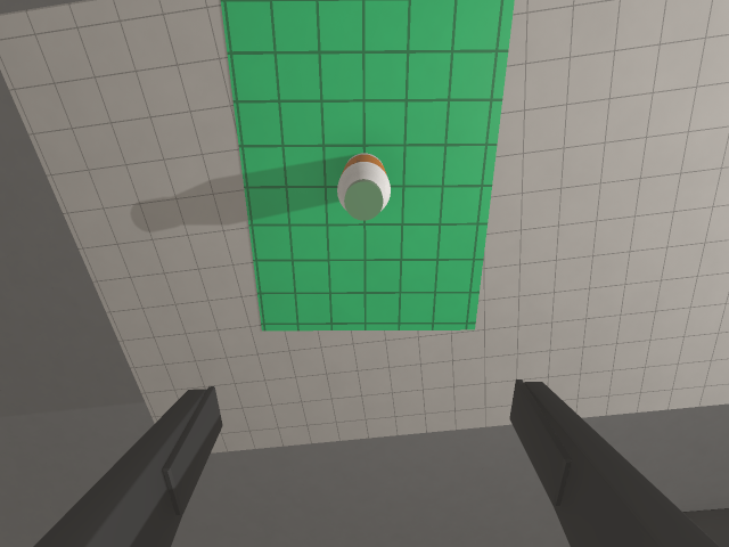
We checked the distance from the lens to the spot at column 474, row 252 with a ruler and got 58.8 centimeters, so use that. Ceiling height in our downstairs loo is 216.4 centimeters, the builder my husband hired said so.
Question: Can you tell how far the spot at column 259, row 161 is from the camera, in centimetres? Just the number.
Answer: 53.7

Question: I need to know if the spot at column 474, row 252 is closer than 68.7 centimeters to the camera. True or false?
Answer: true

